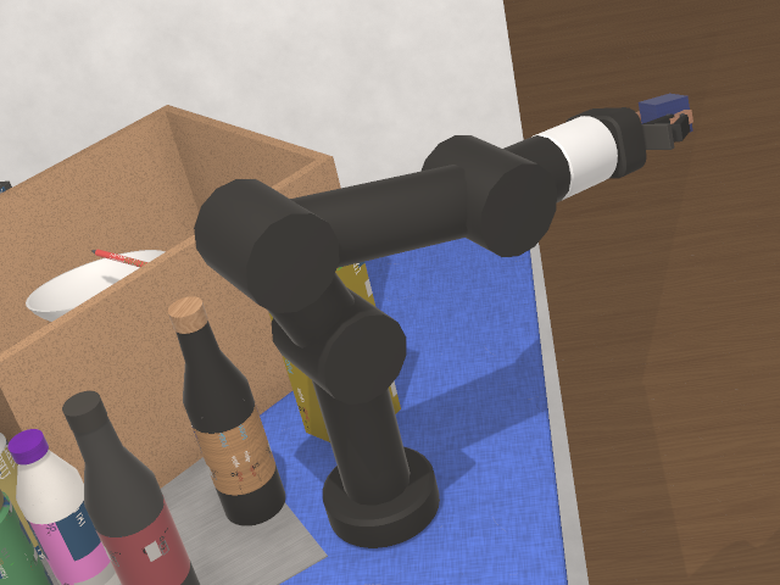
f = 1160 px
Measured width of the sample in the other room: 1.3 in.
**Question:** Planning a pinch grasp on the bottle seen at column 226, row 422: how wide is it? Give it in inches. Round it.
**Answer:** 2

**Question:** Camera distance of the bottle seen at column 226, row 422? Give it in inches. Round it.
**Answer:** 40

